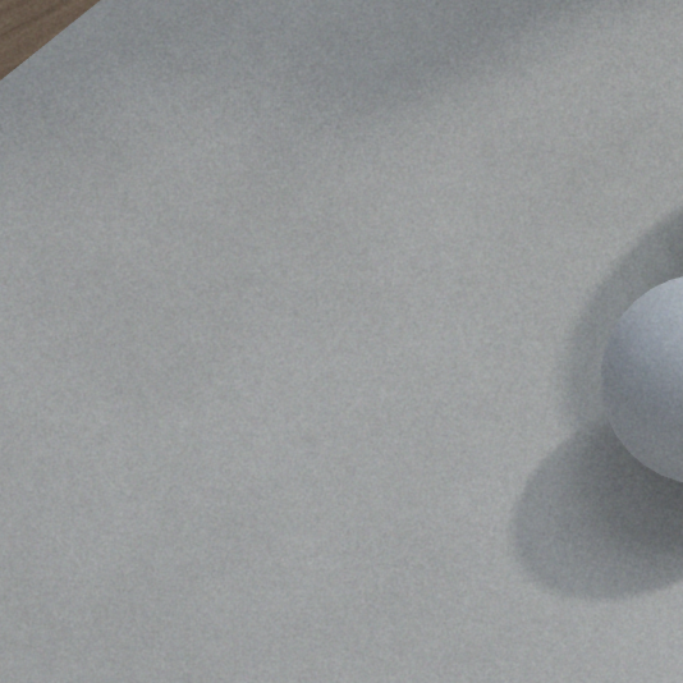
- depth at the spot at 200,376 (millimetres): 354
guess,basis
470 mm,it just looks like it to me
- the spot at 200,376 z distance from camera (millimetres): 354
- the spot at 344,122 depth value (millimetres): 388
